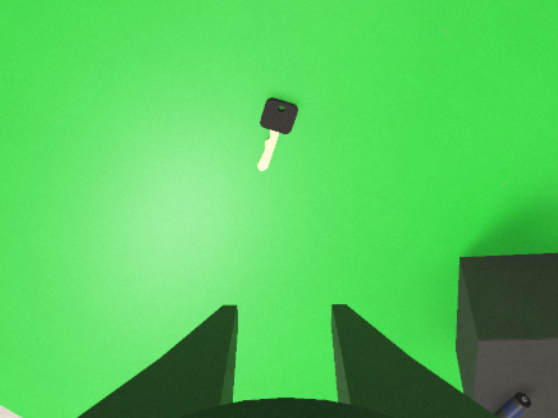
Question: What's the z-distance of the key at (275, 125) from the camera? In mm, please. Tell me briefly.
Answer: Looks like 345mm.

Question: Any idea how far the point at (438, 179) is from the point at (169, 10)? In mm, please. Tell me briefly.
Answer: Looks like 185mm.

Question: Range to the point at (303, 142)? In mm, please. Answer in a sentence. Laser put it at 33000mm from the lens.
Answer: Roughly 354mm. The 33000mm figure must have the wrong number or unit.

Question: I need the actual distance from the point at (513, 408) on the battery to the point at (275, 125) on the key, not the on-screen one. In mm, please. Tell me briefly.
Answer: 224mm or so.

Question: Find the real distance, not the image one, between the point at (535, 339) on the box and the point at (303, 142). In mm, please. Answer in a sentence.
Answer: I'd say 174mm.

